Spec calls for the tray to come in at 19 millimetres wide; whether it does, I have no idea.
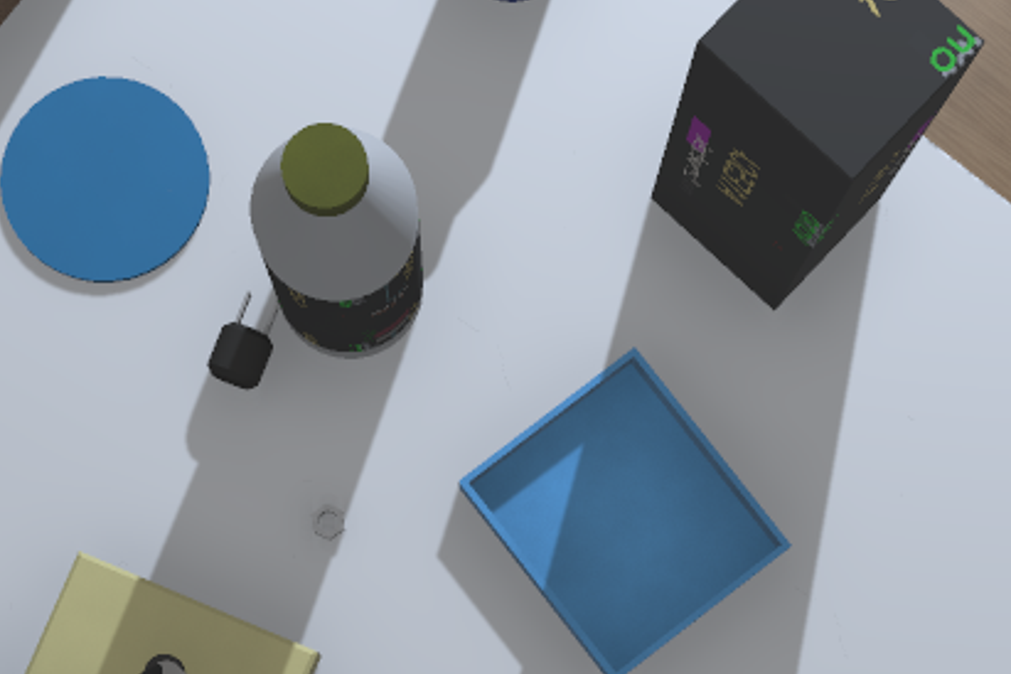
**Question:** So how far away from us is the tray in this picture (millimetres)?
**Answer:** Looks like 1033 millimetres.

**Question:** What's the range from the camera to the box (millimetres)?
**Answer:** 835 millimetres or so.

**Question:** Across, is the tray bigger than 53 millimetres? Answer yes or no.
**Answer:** yes

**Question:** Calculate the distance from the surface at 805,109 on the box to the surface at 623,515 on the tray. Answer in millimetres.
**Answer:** approx 244 millimetres

